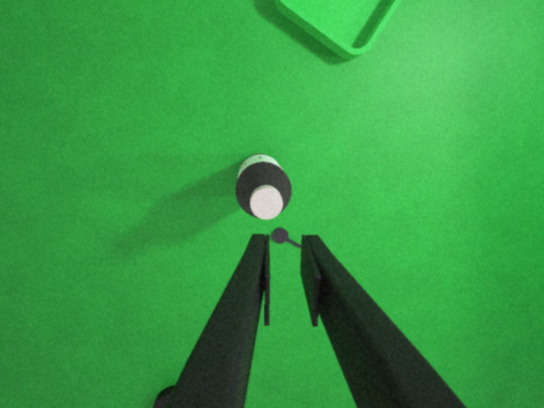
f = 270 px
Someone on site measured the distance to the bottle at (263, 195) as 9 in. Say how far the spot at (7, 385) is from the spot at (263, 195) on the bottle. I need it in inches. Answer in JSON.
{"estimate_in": 21}
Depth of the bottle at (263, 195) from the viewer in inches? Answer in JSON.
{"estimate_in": 9}
